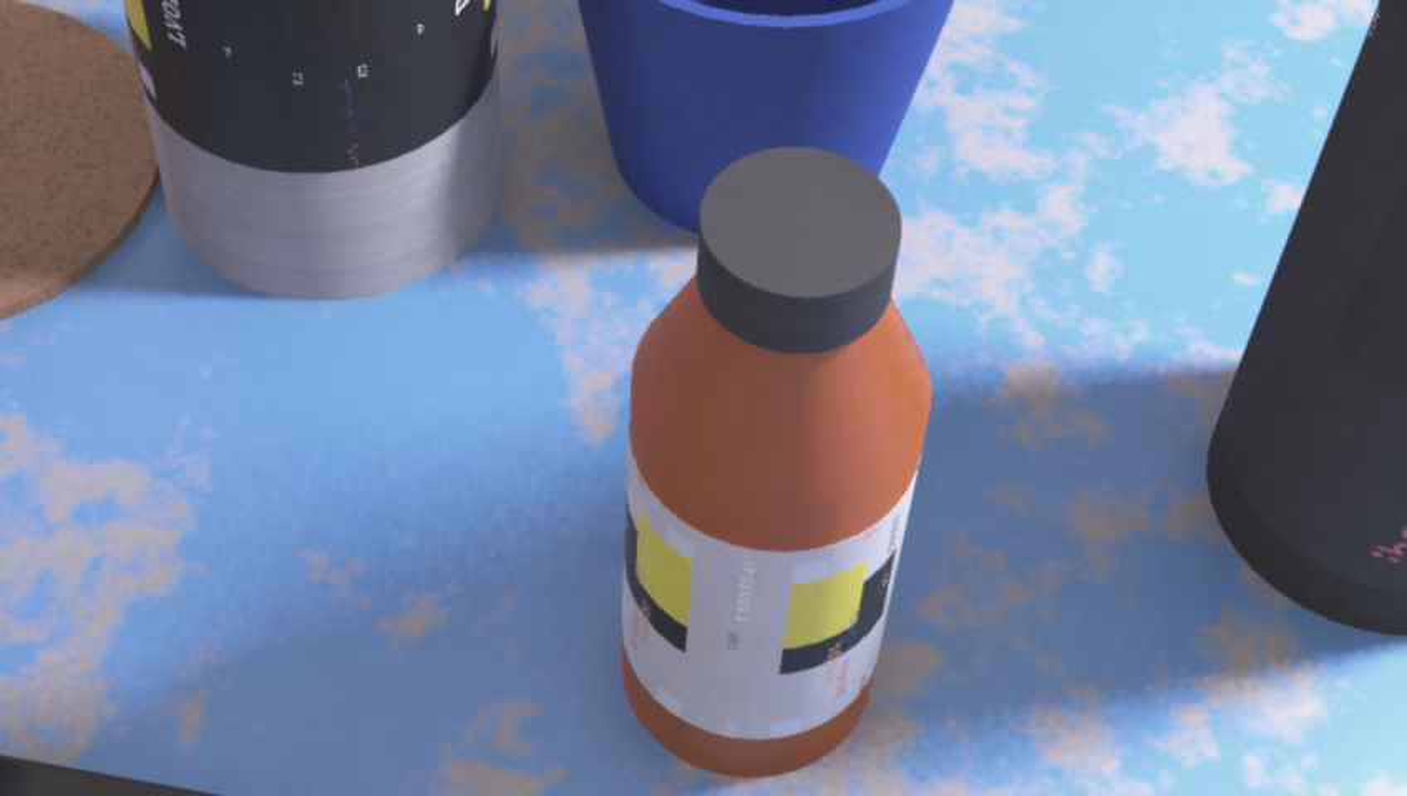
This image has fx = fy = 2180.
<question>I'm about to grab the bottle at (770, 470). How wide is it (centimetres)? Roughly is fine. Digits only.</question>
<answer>5</answer>
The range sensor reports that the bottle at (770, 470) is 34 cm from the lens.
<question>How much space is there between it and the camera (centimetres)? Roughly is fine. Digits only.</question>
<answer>34</answer>
